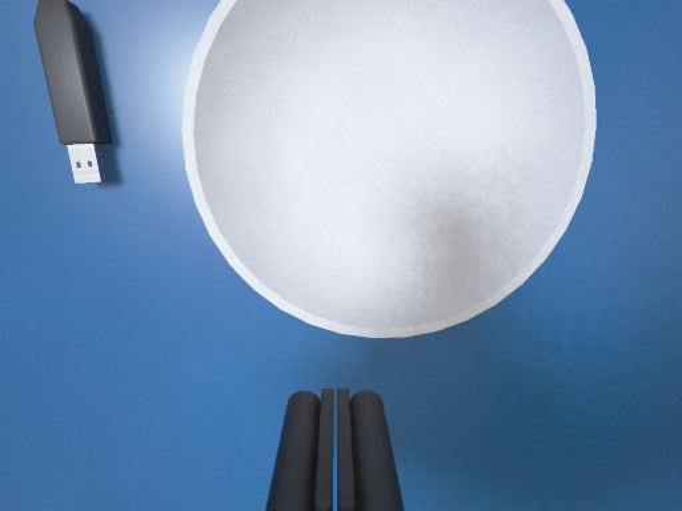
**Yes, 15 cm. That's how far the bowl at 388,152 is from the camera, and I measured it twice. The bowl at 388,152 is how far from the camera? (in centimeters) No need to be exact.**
15

